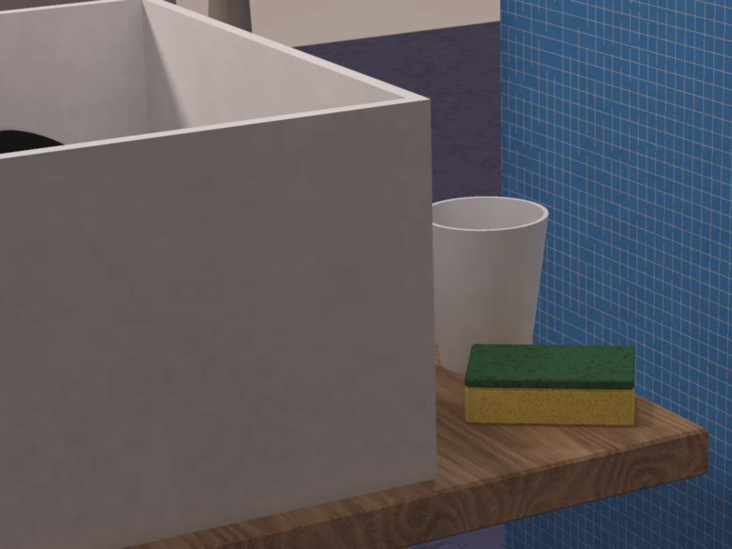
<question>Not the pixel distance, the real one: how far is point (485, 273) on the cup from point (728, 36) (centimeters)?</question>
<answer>52.6 centimetres.</answer>
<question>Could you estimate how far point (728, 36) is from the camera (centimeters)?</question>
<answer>186 centimetres.</answer>
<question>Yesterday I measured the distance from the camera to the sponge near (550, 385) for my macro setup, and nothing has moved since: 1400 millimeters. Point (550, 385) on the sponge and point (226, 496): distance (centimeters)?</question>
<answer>23.9 centimetres.</answer>
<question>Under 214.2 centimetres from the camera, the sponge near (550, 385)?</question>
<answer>Yes.</answer>
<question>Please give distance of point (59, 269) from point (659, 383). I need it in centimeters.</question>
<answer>101.5 centimetres.</answer>
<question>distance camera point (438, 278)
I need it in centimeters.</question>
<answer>149.1 centimetres.</answer>
